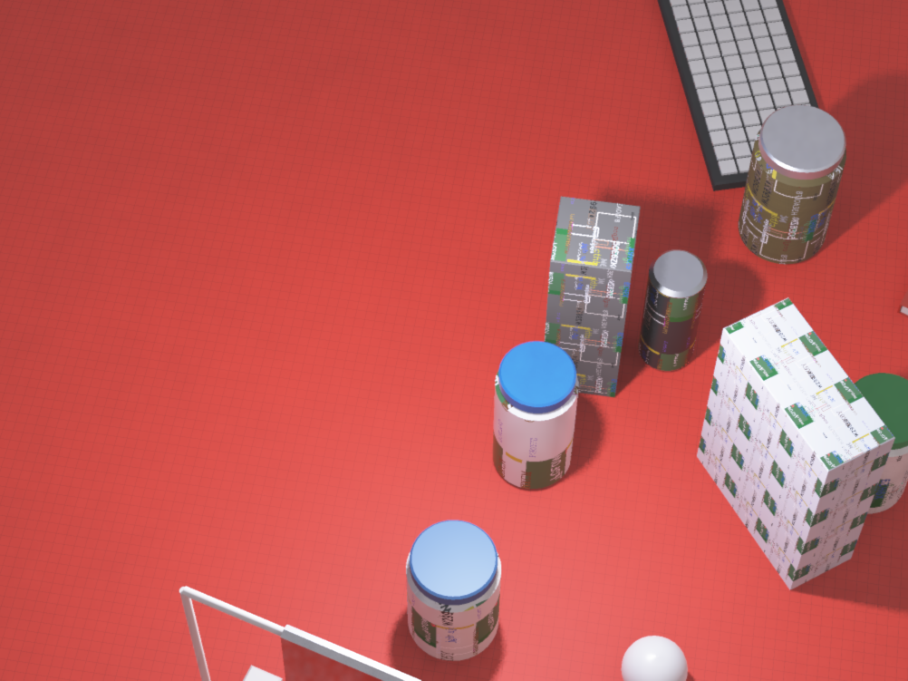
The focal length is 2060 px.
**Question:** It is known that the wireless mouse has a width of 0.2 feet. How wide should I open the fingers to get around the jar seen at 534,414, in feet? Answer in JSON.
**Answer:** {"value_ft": 0.2}

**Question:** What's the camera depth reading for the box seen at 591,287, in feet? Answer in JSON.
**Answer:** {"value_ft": 5.9}

